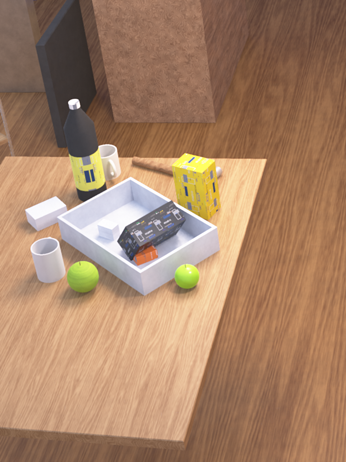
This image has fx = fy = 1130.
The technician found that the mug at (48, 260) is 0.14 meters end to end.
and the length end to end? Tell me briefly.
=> It's 0.14 meters long.
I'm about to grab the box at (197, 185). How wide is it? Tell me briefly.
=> 0.14 meters
